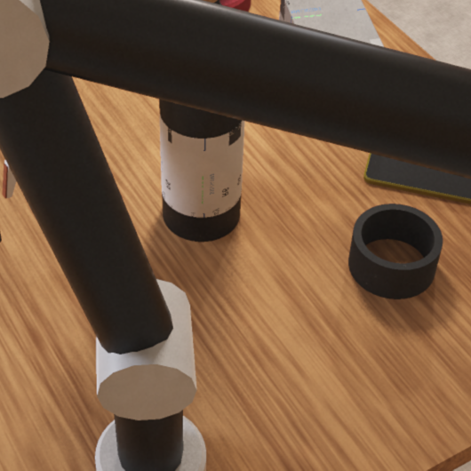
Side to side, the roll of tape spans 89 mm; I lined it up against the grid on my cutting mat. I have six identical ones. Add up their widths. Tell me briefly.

It works out to 534 mm.

